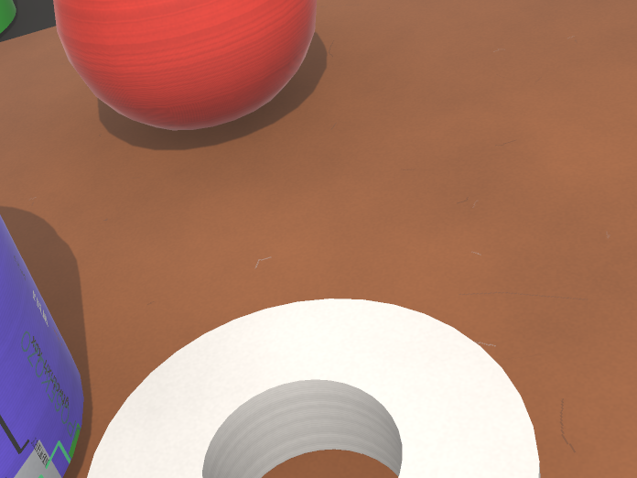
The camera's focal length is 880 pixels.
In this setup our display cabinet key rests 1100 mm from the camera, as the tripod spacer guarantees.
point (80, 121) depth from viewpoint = 284 mm
